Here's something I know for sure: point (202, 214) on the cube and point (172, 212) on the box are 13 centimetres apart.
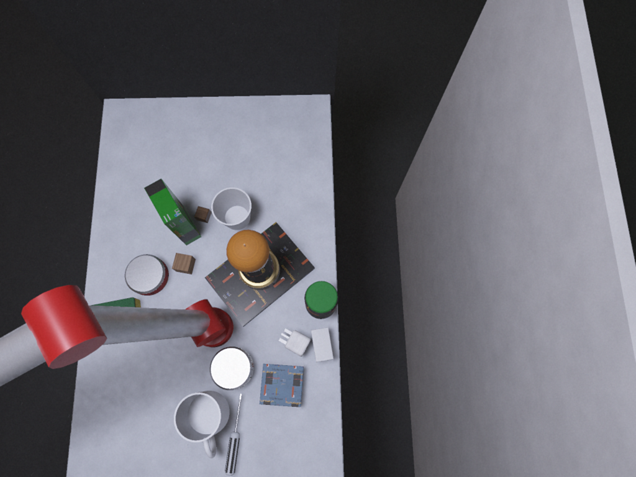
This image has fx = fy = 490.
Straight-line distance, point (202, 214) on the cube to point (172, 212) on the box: 13 centimetres.
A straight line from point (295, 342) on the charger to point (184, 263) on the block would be 26 centimetres long.
